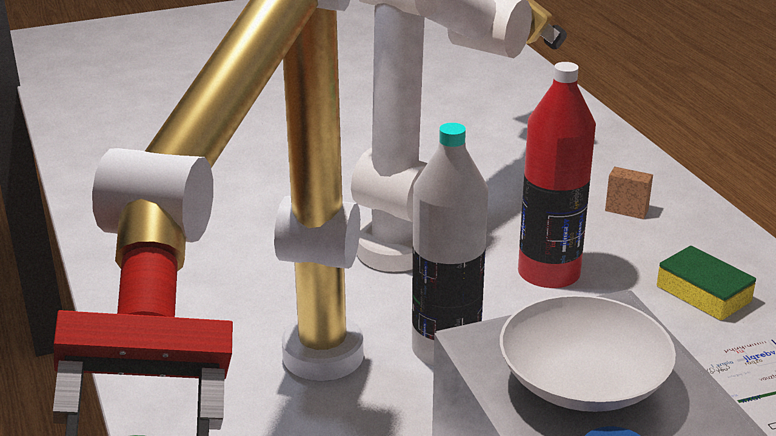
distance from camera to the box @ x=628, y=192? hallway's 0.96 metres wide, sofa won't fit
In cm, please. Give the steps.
Real size ≈ 6.5 cm
Edge pixels: (607, 188), (650, 197)
Apparent size = √((650 - 607)² + (197 - 188)²) = 44 px
Focal length ≈ 1130 px
Depth = focal length × real size / apparent size = 1130 × 6.5 / 44 = 166.9 cm
